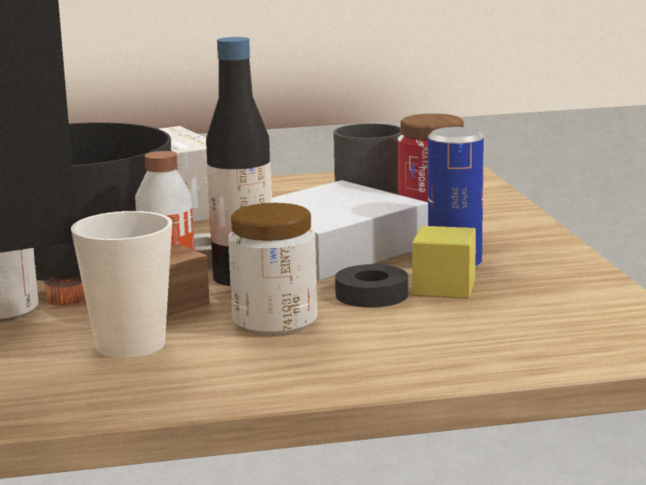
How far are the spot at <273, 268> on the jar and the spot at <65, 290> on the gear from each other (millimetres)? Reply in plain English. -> The 3D distance between the spot at <273, 268> on the jar and the spot at <65, 290> on the gear comes to 224 mm.
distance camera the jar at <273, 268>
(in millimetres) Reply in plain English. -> Measured from the camera, the jar at <273, 268> is 1110 mm away.
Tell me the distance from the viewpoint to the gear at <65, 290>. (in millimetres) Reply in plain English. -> The distance between the lens and the gear at <65, 290> is 1216 mm.
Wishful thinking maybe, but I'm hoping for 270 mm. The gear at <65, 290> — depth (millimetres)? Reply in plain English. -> The gear at <65, 290> has a depth from the camera of 1216 mm.
